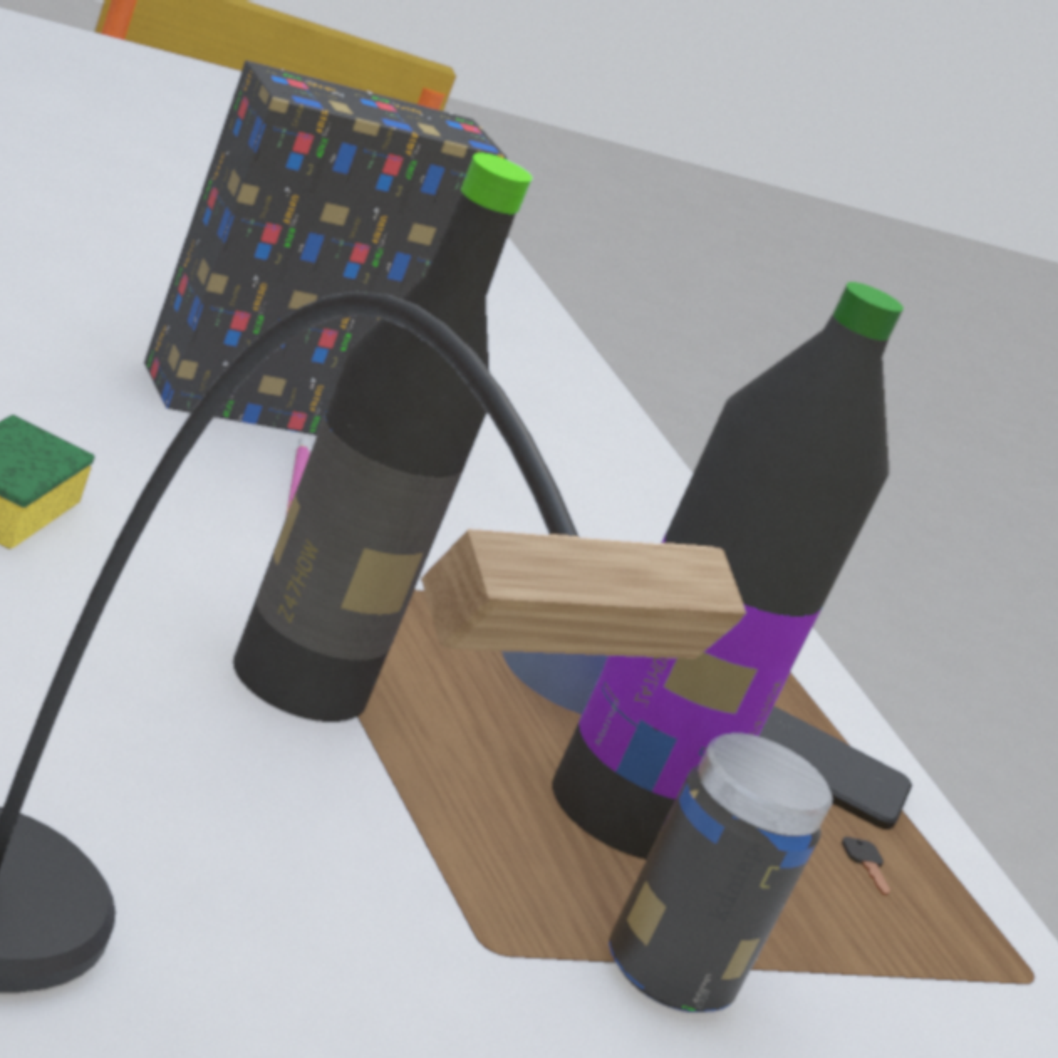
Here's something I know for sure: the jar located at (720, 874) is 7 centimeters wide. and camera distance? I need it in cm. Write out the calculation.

Actual size = 7.0 cm (given)
Edge pixels: (655, 842), (783, 906)
Size in the image = √((783 − 655)² + (906 − 842)²) = 143 px
Focal length ≈ 2290 px
Distance = focal length × actual size ÷ size in the image = 2290 × 7.0 ÷ 143 = 112.1 cm
